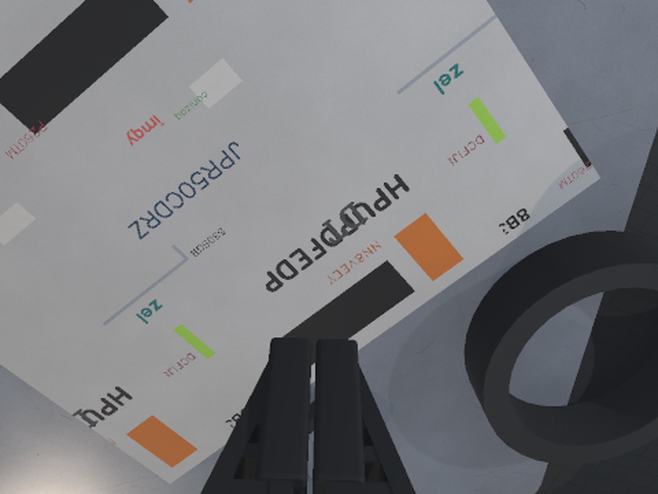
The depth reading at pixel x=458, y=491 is 35 cm.
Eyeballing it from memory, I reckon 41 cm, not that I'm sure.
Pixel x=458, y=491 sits 35 cm from the camera.
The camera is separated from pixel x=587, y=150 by 27 cm.
